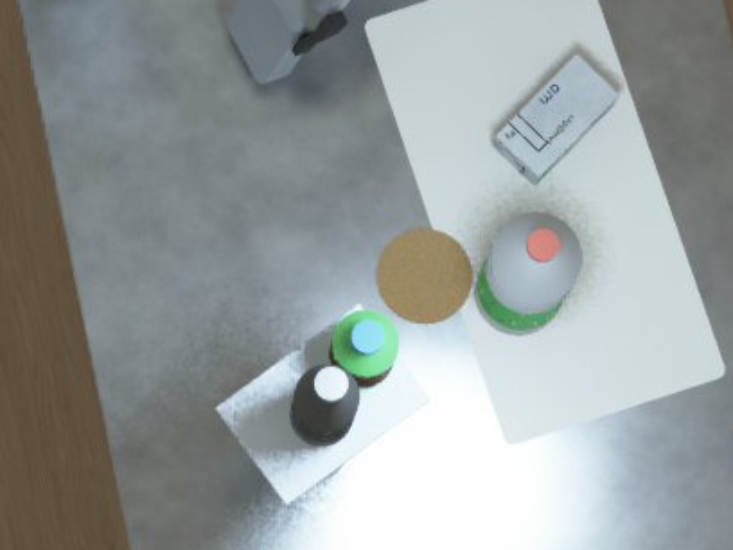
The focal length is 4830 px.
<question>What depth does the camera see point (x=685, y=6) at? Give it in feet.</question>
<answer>around 16.2 ft</answer>
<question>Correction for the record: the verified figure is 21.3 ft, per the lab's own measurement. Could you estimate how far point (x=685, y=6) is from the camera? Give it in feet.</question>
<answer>21.3 ft</answer>
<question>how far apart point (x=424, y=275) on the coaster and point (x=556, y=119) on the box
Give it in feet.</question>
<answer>around 0.9 ft</answer>
